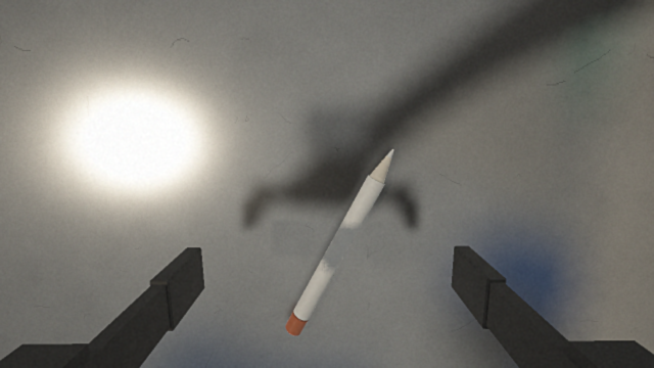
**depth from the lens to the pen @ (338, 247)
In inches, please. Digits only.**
6.2

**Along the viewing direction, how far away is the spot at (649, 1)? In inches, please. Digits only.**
5.7

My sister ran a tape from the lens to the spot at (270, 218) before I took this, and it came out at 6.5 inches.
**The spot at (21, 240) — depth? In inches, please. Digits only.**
6.7

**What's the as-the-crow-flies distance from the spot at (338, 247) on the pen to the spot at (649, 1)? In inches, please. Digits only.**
7.1

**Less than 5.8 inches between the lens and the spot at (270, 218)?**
No

